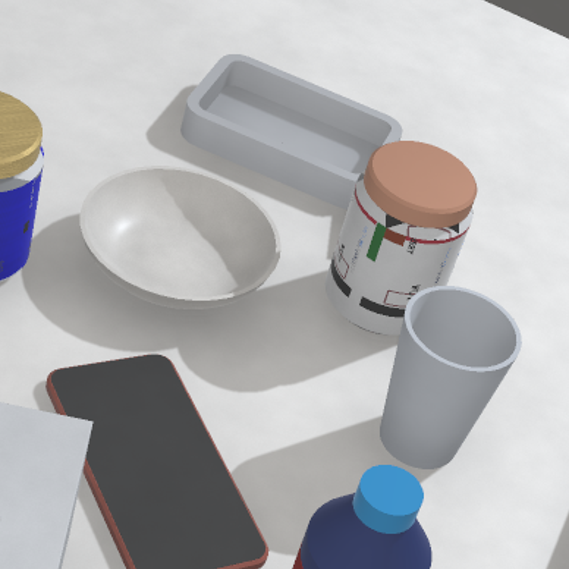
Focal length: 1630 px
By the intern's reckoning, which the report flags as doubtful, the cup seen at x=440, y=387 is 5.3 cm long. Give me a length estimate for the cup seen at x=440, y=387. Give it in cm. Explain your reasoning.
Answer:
Distance from the camera ≈ 92.4 cm
Edges: (432, 468), (471, 290)
Size in the image = √((471 - 432)² + (468 - 290)²) = 182 px
Actual size = distance from the camera · size in the image / focal length = 92.4 · 182 / 1630 = 10.3 cm
